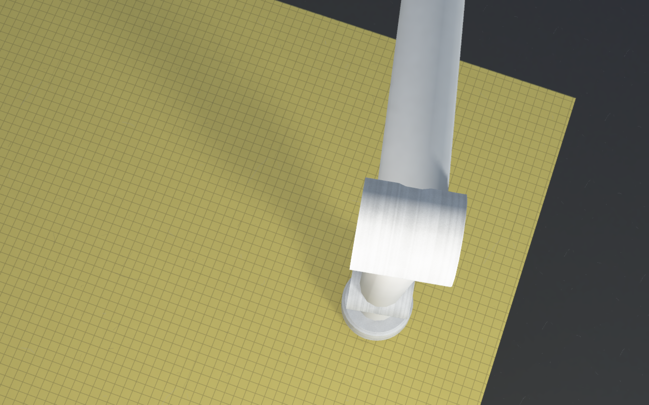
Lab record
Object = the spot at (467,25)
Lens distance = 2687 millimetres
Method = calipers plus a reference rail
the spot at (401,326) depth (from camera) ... 1651 millimetres
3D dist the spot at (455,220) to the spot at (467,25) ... 1827 millimetres
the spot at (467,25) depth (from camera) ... 2687 millimetres
